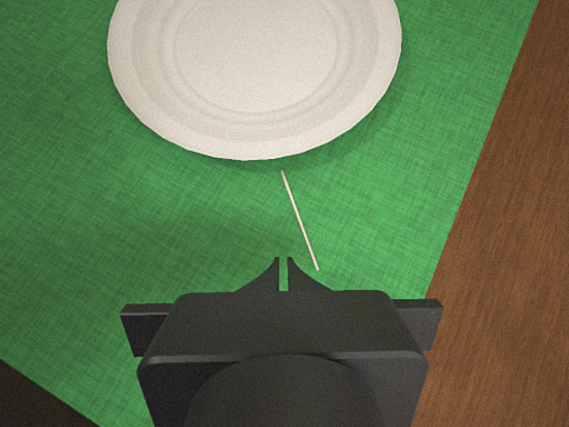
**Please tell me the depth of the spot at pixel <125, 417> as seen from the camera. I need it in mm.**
~161 mm.

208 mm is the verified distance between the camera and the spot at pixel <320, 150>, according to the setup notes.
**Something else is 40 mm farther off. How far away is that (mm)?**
248 mm.

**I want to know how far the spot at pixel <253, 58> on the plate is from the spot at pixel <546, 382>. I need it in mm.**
~1089 mm.

